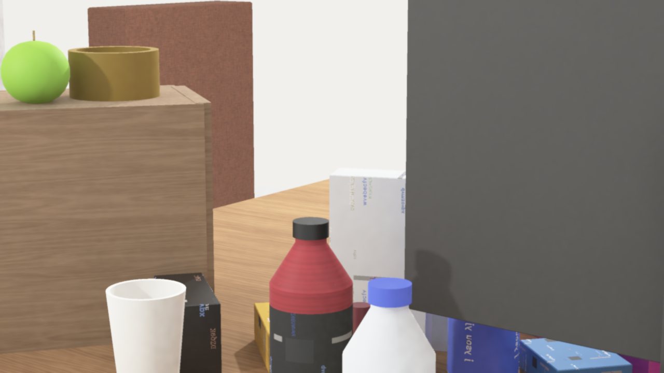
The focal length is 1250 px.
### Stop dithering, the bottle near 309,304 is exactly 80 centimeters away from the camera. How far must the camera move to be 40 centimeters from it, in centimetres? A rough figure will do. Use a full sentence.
That would be 40 centimeters.

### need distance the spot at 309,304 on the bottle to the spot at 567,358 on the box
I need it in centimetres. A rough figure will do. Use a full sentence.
In the real scene, the spot at 309,304 on the bottle and the spot at 567,358 on the box are separated by 21 centimeters, point to point.

